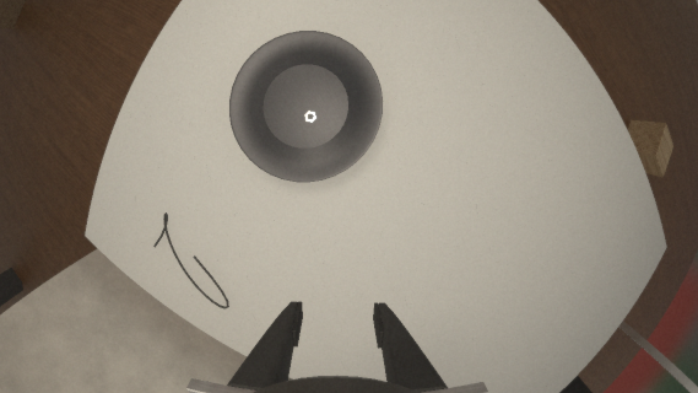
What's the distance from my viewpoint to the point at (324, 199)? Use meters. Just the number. 0.376
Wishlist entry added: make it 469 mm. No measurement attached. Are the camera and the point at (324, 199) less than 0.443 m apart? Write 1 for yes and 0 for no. 1
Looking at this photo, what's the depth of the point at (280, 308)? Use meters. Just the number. 0.414
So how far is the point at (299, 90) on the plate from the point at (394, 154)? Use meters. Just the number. 0.15
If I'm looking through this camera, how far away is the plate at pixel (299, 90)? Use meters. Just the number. 0.337
